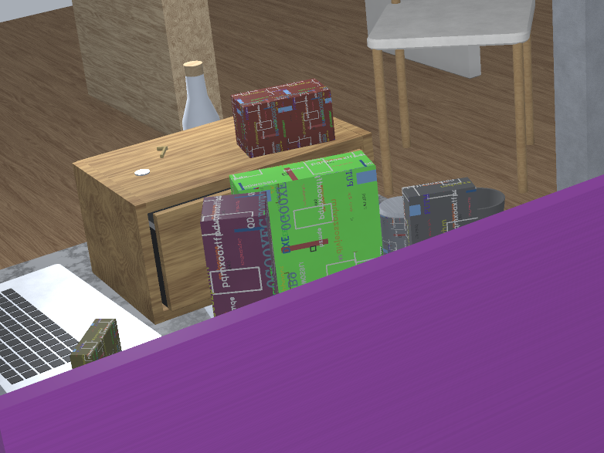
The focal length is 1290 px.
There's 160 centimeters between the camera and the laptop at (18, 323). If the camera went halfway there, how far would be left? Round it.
That comes to 80 centimeters.

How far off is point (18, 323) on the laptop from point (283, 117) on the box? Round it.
It comes to 42 centimeters.

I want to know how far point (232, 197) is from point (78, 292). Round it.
It comes to 44 centimeters.

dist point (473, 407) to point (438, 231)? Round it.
43 centimeters

